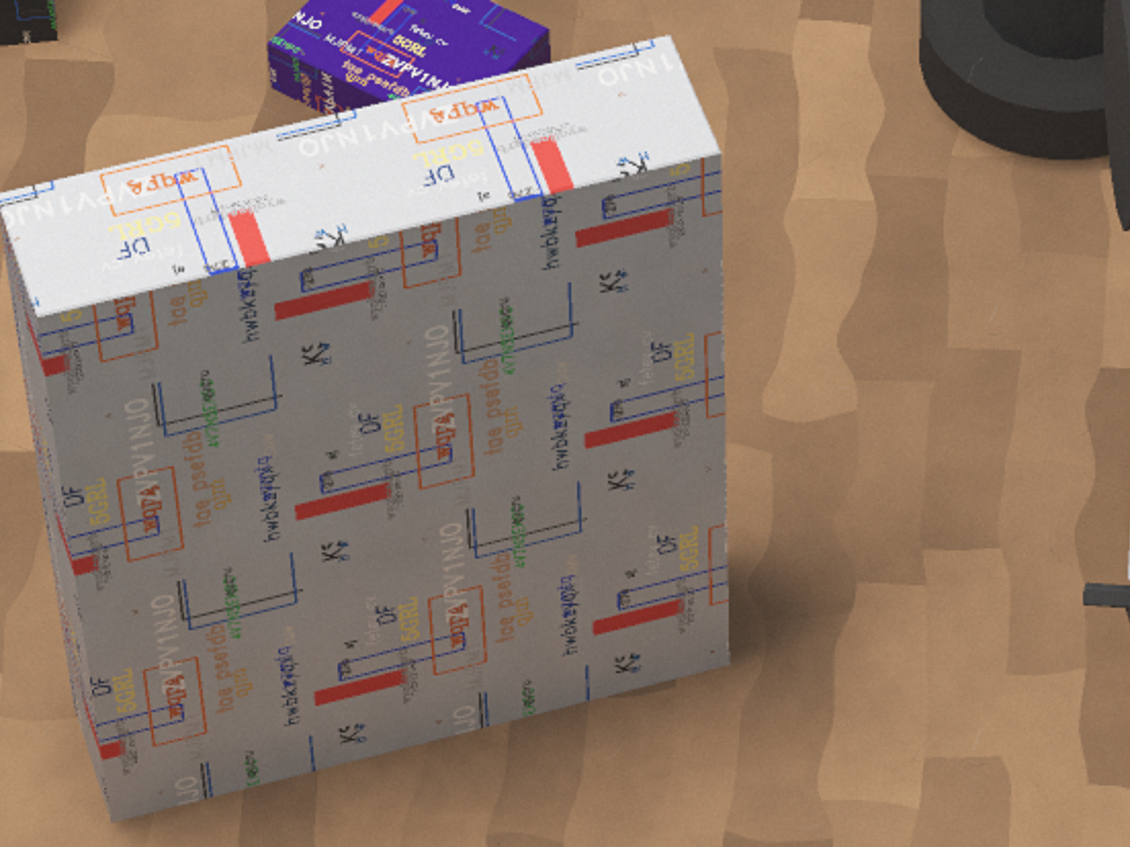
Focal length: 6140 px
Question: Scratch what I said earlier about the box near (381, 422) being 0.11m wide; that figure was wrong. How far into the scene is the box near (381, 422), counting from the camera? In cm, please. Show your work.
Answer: Physical size ≈ 23.4 cm
Endpoints: (44, 510), (724, 349)
Apparent size = √((724 - 44)² + (510 - 349)²) = 699 px
Depth = focal length × physical size / apparent size = 6140 × 23.4 / 699 = 205.5 cm
